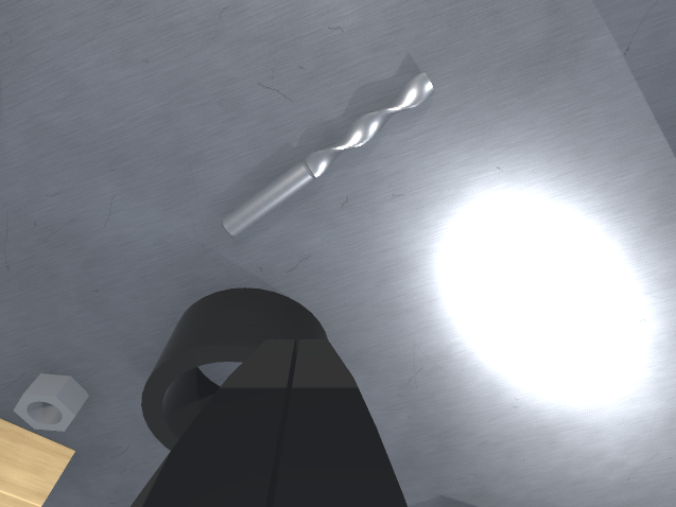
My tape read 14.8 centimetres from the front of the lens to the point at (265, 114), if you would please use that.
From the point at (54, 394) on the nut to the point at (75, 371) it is 1.3 centimetres.
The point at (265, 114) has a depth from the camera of 14.8 centimetres.
